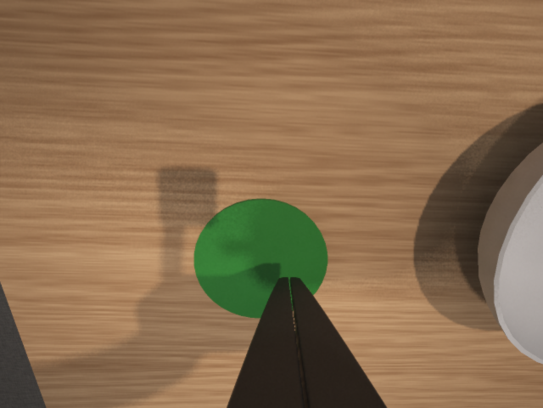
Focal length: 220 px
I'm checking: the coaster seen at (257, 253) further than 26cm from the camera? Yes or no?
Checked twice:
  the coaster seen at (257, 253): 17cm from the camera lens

No.

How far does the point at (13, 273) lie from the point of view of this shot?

~17cm.

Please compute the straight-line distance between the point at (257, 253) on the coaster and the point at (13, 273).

~19cm.

